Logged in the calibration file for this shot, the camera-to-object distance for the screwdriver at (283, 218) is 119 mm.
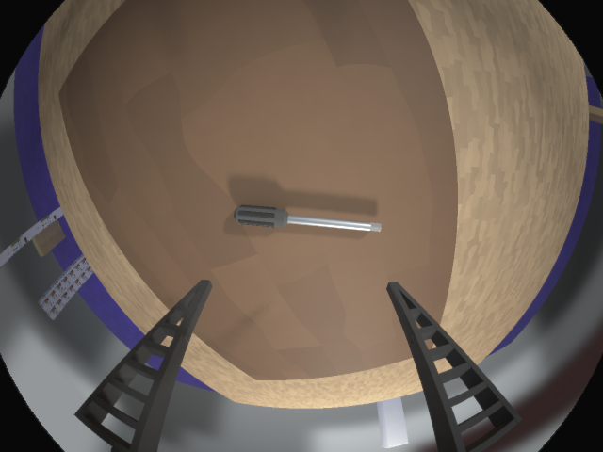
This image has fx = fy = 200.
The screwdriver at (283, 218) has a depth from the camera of 119 mm.
